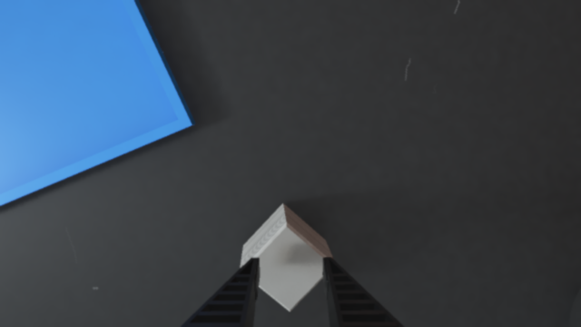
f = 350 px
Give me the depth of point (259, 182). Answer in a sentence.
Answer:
Measured from the camera, point (259, 182) is 210 mm away.
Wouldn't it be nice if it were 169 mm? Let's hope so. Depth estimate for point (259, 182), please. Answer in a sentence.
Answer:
Point (259, 182) is at a depth of 210 mm.
